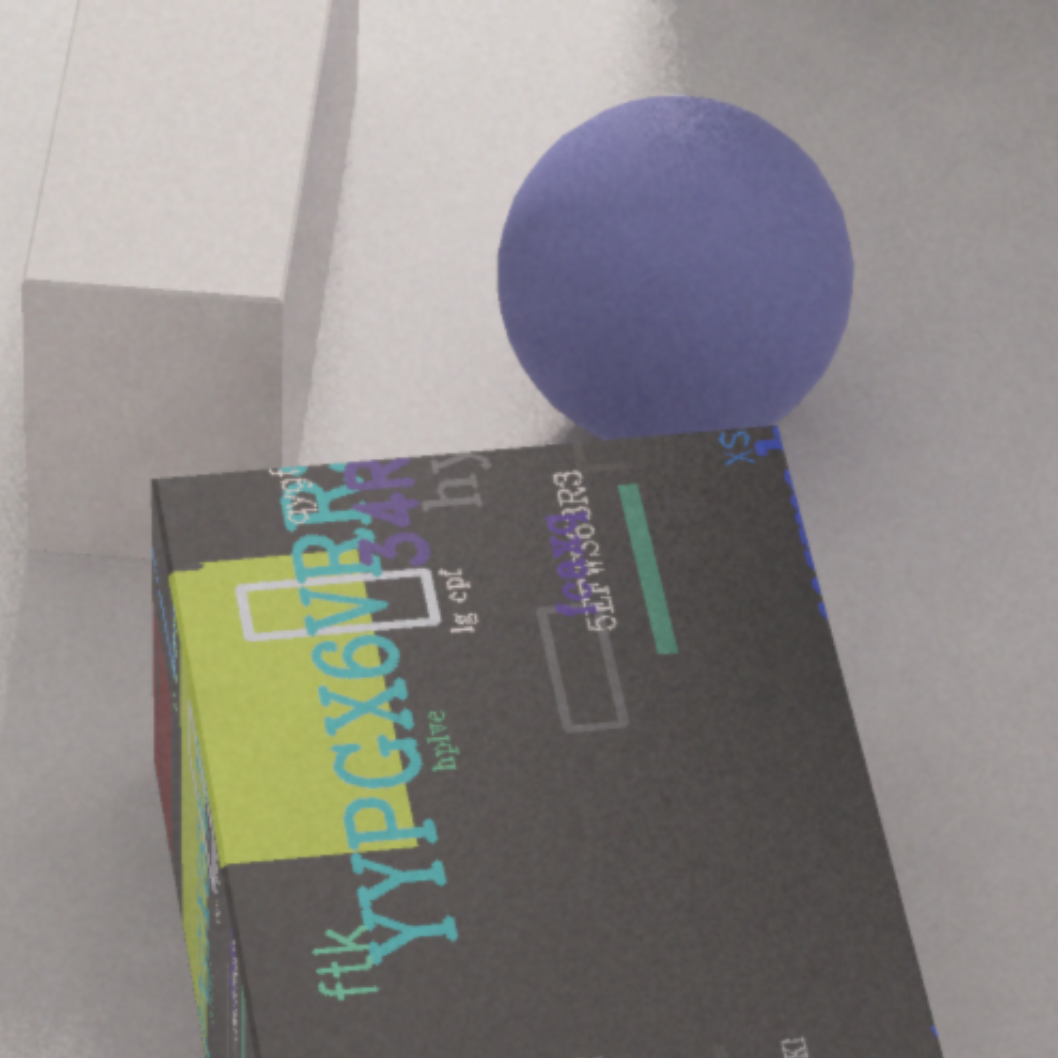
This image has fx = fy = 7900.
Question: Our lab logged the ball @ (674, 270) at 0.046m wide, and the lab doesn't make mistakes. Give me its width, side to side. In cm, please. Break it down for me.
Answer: True span ≈ 4.6 cm (as stated)
Answer: 4.6 cm
